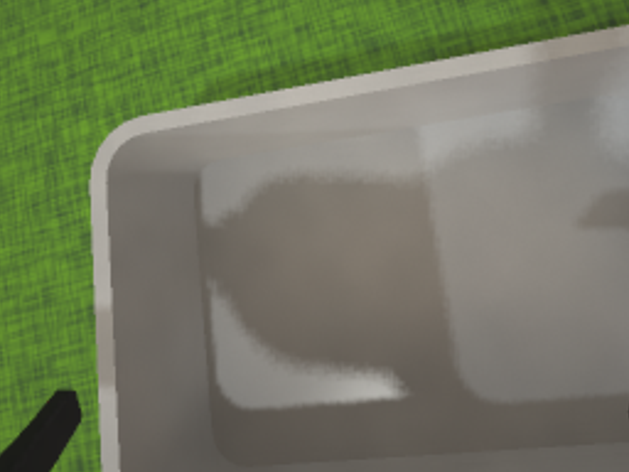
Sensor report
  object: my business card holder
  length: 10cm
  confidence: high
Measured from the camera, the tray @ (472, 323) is 13.8cm away.
